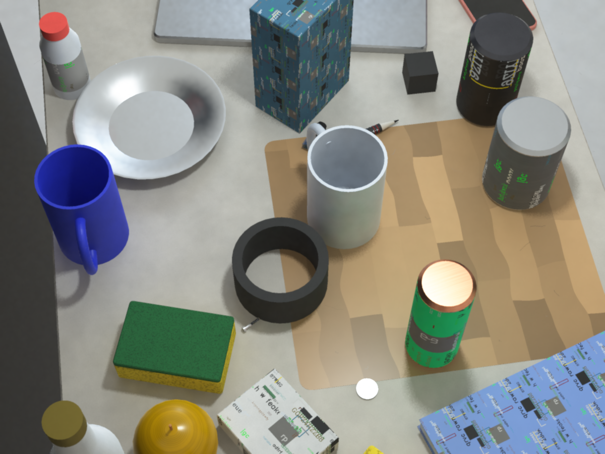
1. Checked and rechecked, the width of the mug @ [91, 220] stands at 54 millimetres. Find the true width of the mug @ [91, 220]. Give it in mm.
54 millimetres
